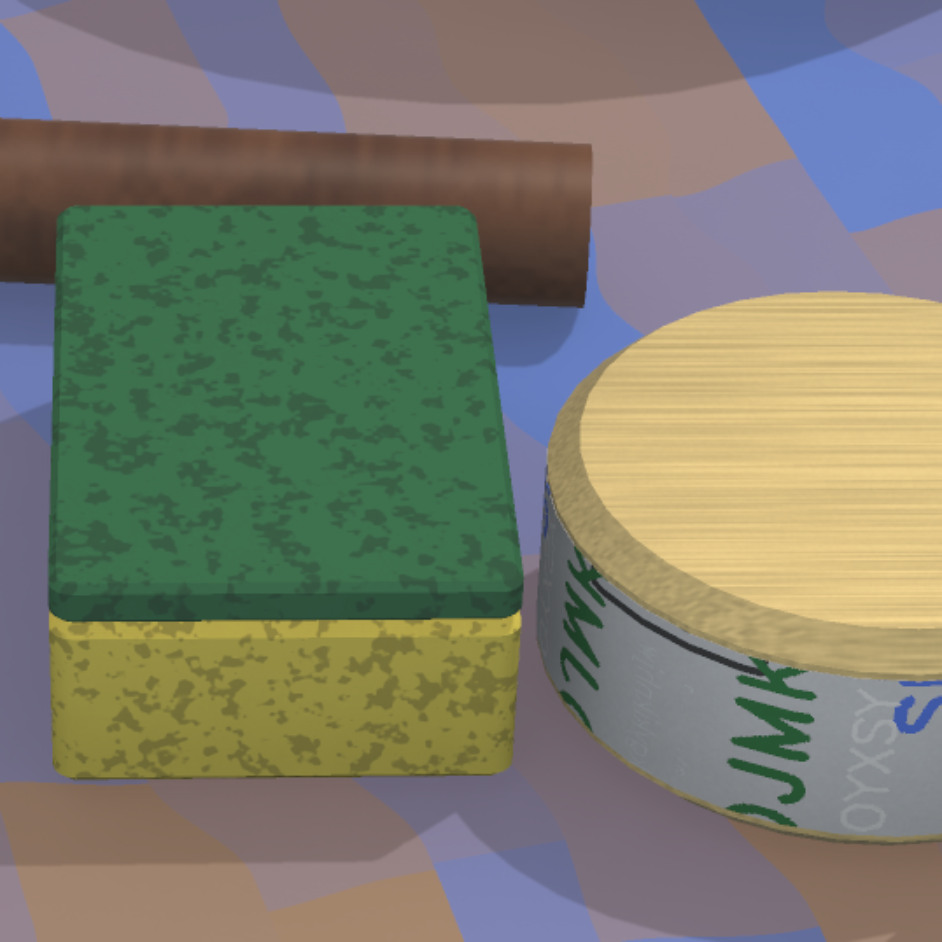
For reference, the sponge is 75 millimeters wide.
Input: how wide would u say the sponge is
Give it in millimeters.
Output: 75mm
